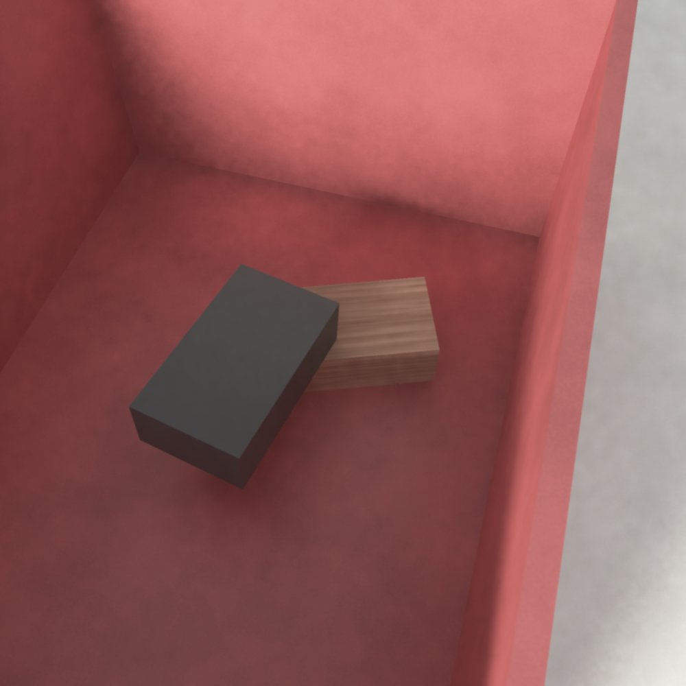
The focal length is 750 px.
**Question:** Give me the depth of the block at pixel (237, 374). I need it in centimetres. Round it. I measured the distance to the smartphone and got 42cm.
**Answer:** 35cm.

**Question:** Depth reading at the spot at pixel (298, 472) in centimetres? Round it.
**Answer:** 40cm.

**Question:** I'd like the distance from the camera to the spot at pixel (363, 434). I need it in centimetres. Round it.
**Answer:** 41cm.

